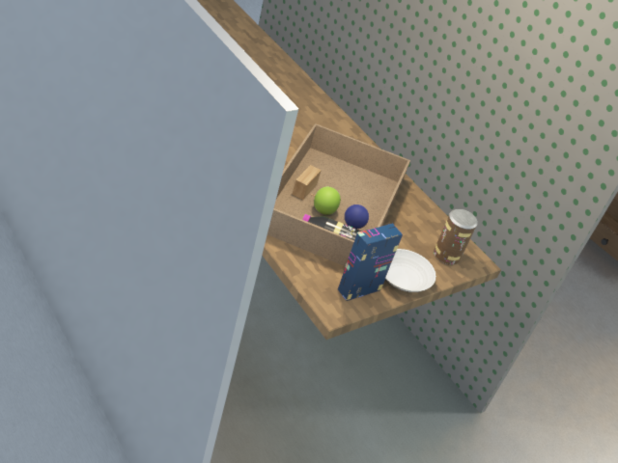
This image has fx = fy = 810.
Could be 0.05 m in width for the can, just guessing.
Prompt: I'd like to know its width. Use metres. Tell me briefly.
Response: Maybe 0.06 m.

